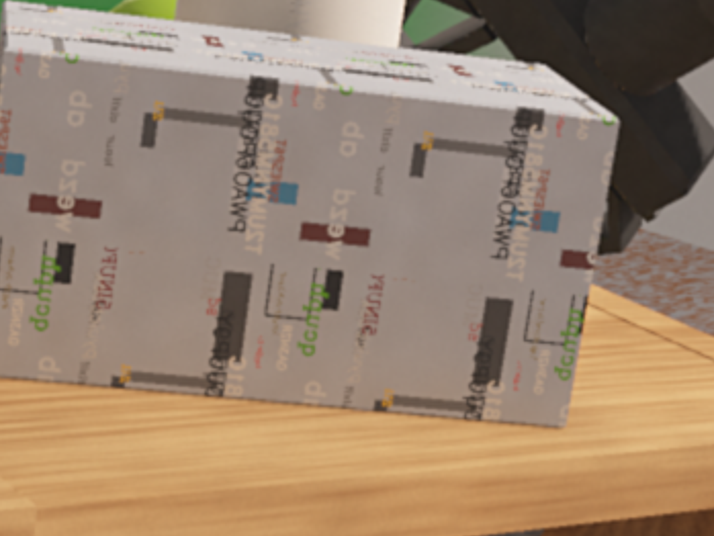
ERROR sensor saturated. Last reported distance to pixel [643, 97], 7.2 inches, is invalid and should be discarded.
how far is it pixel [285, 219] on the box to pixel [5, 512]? 4.2 inches
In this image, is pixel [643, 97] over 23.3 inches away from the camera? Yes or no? yes
